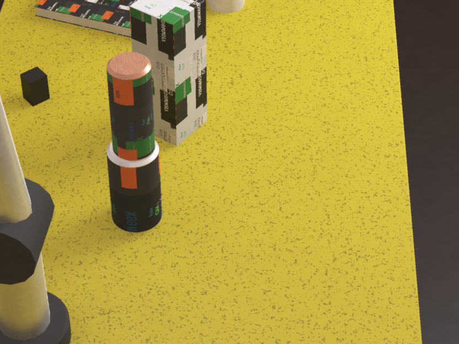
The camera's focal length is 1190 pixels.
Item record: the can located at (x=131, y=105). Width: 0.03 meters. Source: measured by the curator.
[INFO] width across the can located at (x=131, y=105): 0.03 meters
